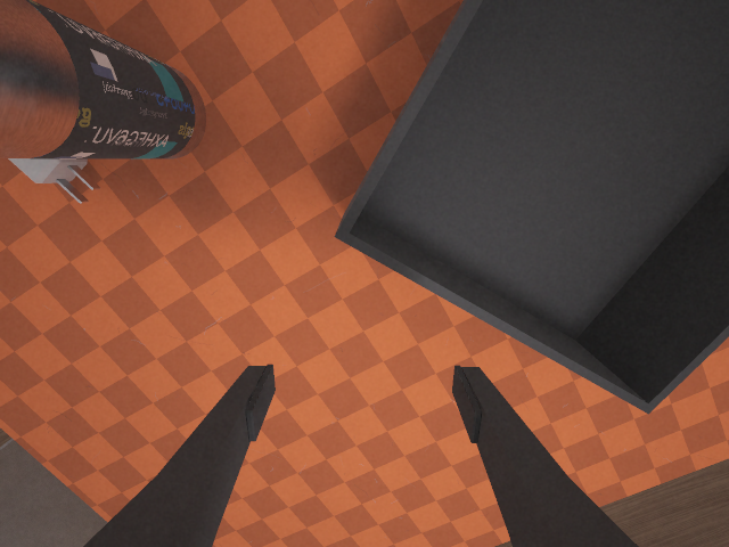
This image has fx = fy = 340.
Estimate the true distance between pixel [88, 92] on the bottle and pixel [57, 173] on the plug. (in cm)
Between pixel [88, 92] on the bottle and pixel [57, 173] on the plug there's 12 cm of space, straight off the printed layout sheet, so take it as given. 12
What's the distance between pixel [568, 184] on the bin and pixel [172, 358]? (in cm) 31.3
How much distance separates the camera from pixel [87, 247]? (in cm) 24.2
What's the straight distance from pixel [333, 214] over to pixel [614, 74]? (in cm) 18.8
